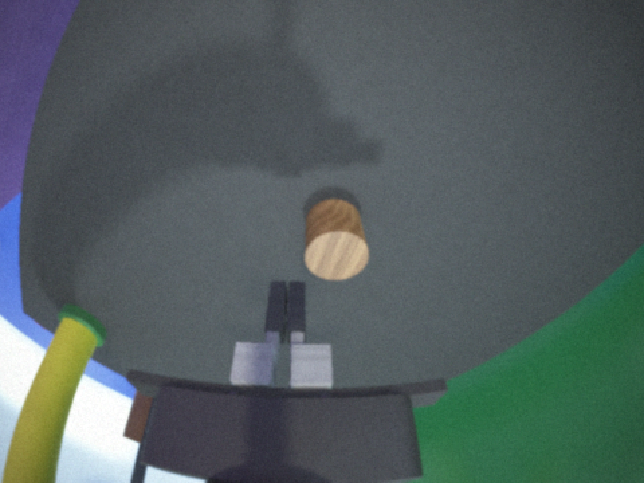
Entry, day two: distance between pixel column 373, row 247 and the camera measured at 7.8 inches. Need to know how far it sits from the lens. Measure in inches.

7.8 inches

